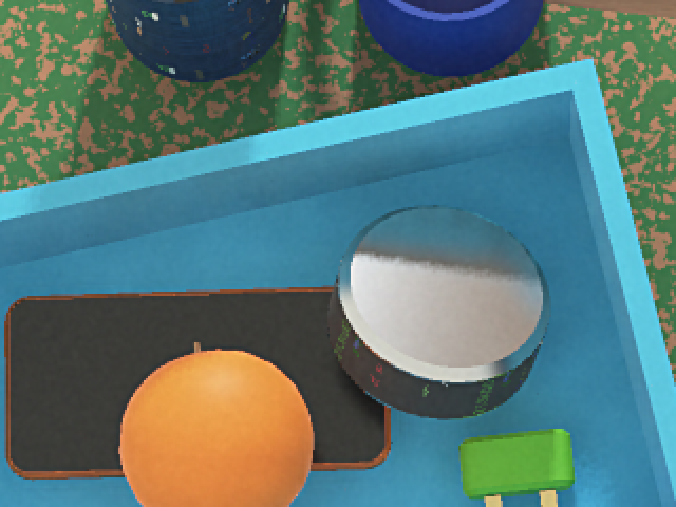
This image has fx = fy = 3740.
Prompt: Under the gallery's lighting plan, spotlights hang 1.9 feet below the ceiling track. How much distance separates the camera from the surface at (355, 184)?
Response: 5 feet.

